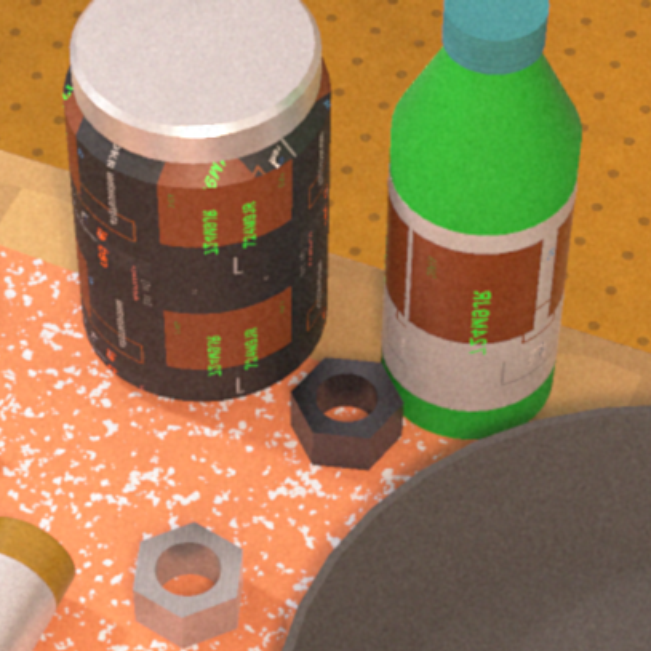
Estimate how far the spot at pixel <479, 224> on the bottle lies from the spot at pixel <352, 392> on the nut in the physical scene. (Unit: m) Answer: 0.101
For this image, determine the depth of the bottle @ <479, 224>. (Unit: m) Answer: 0.832
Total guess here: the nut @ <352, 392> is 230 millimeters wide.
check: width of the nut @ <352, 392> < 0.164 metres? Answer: Yes.
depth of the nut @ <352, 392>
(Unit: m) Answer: 0.916
